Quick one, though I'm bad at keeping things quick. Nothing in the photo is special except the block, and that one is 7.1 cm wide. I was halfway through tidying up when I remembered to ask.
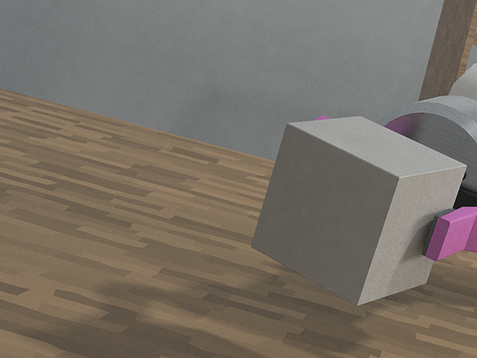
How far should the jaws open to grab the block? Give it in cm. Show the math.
Physical span = 7.1 cm (given)
Answer: 7.1 cm
